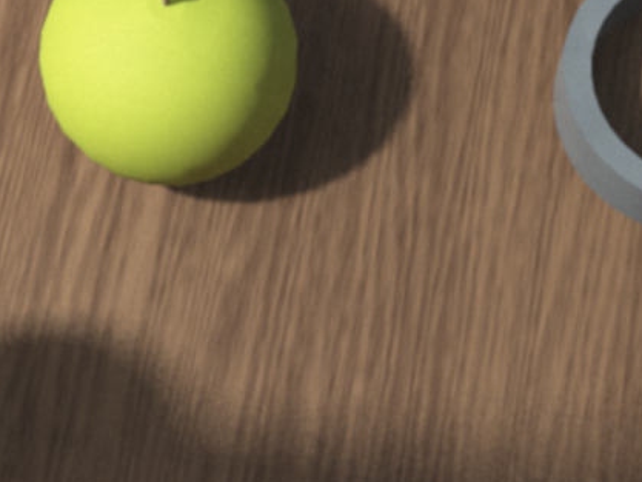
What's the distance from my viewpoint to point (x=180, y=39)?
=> 65.9 centimetres
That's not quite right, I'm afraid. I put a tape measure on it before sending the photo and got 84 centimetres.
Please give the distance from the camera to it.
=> 84 centimetres
